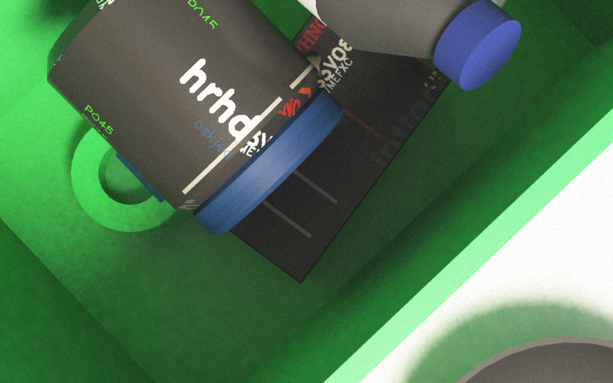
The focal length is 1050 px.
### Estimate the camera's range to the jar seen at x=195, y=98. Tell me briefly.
I'd estimate 38.8 cm.

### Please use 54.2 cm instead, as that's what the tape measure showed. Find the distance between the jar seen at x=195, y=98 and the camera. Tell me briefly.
54.2 cm from the camera.

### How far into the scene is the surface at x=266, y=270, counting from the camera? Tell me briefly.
Depth: 76 cm.

